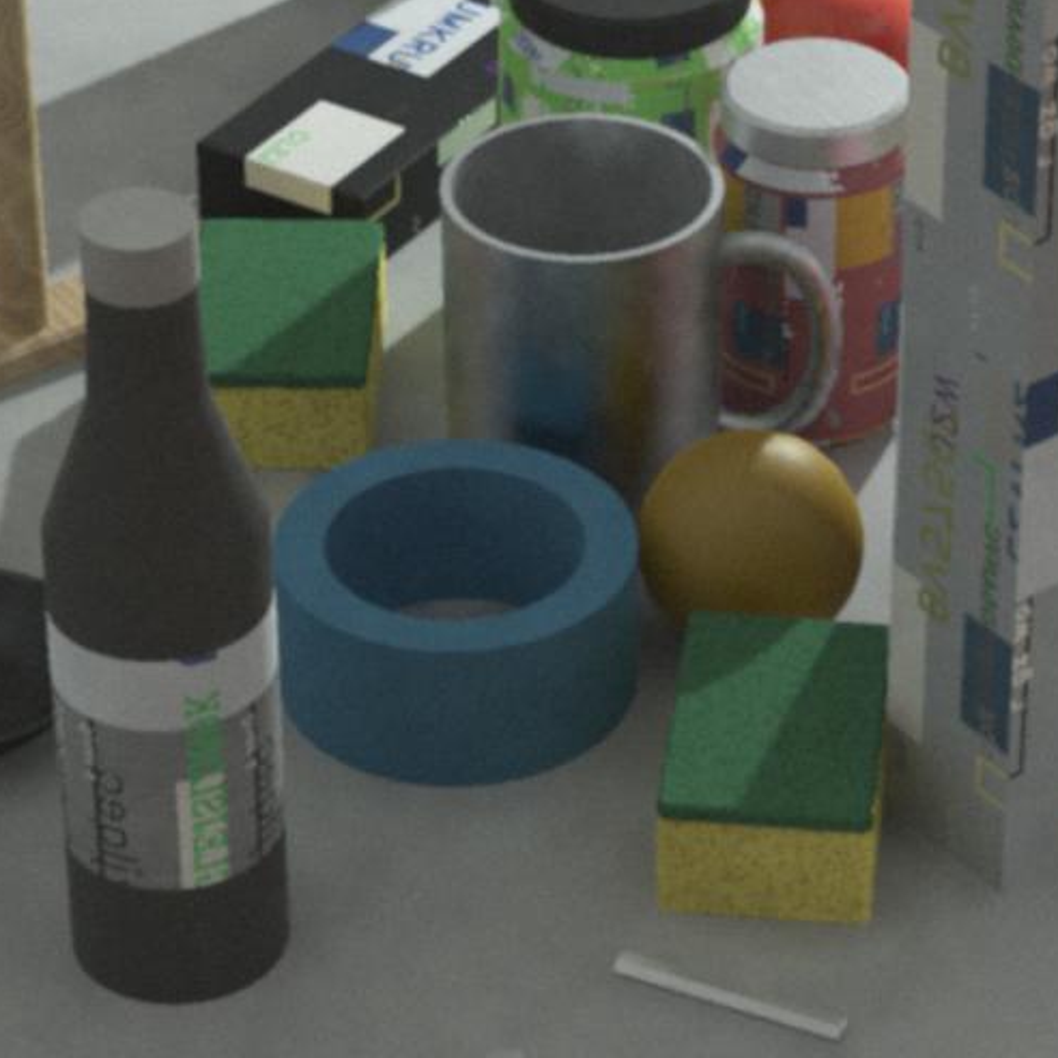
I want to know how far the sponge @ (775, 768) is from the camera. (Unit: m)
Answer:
1.4 m from the camera.
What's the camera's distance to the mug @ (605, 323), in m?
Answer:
It's roughly 1.5 m from the lens.
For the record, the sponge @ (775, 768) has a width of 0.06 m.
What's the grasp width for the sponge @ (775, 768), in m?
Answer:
The stated value is 0.06 m.
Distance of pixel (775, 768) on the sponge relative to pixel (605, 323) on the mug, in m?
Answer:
0.16 m
